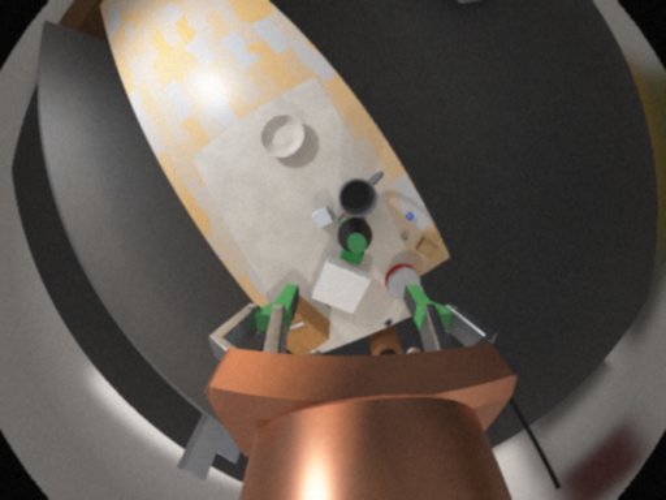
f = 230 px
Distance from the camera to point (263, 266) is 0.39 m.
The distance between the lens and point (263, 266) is 0.39 m.
